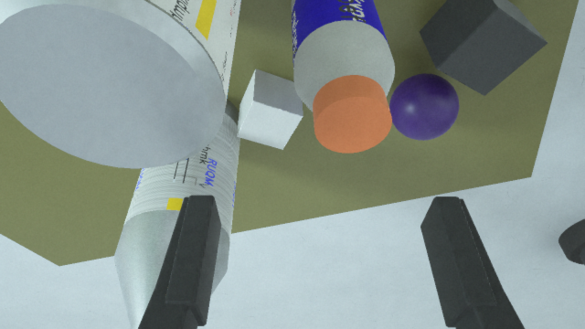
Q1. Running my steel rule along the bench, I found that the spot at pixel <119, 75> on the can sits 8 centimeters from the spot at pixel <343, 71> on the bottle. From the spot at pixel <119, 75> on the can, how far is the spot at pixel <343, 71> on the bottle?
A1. The vector from the spot at pixel <119, 75> on the can to the spot at pixel <343, 71> on the bottle has a length of 8 centimeters.

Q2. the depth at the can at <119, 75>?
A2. The range from the camera to the can at <119, 75> is 9.9 centimeters.

